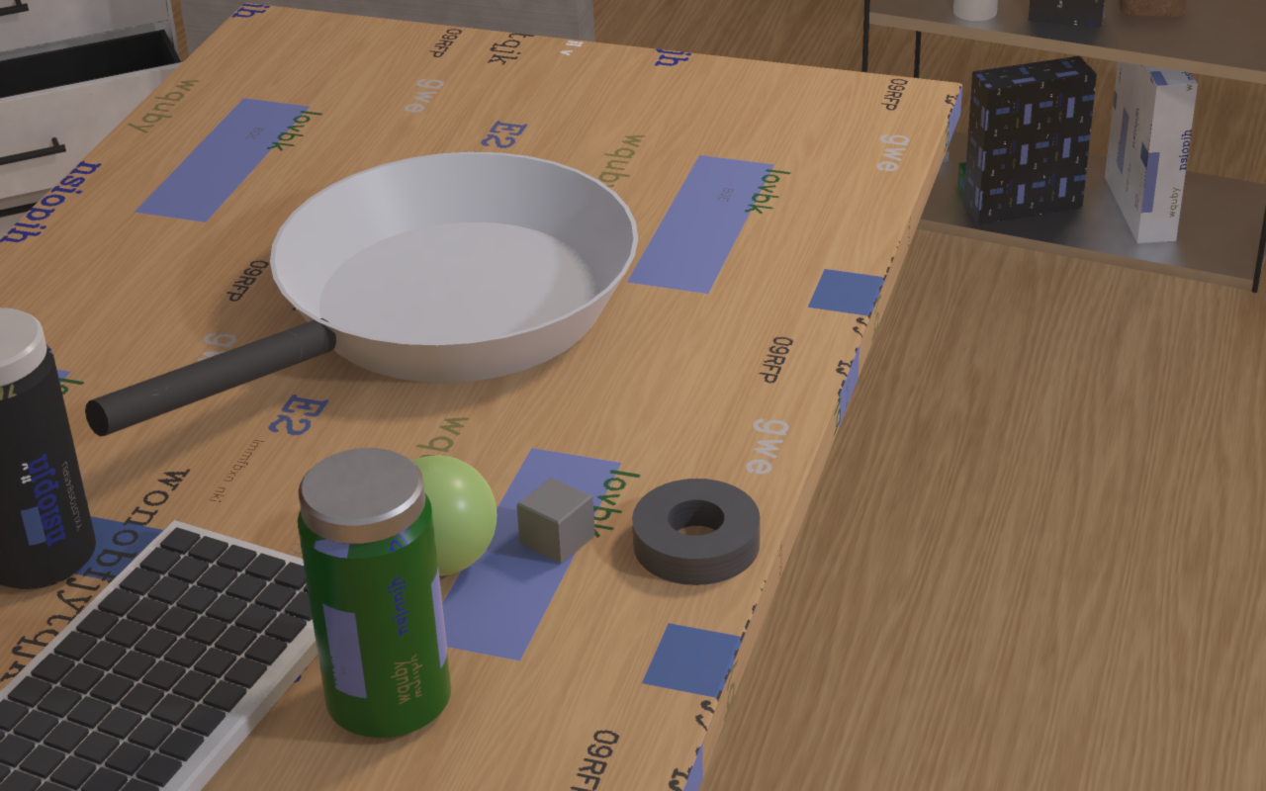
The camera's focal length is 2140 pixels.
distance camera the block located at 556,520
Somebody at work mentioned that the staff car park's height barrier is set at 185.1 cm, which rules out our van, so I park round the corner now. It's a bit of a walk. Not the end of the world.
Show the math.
Actual span ~ 4.7 cm
Endpoints: (520, 502), (592, 537)
Span in the image = sqrt((592 - 520)**2 + (537 - 502)**2) = 80 px
Distance from the camera = focal length * actual span / span in the image = 2140 * 4.7 / 80 = 125.7 cm
